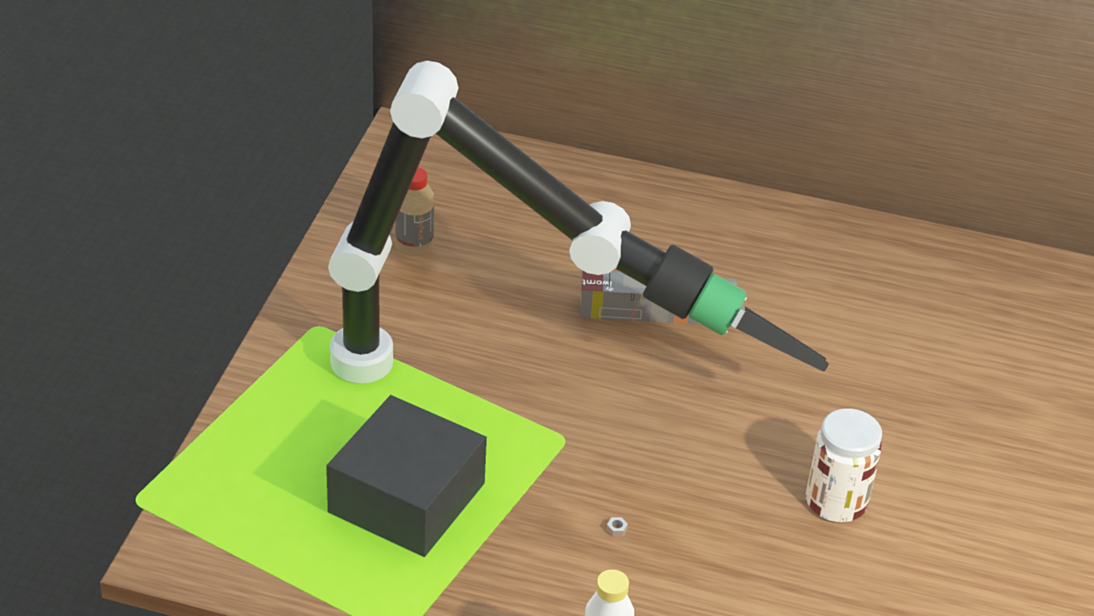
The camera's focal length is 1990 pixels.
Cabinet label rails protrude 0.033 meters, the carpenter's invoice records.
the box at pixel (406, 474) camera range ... 2.1 meters
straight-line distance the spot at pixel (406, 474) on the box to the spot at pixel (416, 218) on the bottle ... 0.45 meters
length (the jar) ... 0.13 meters
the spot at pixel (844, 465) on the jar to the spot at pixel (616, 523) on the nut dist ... 0.25 meters
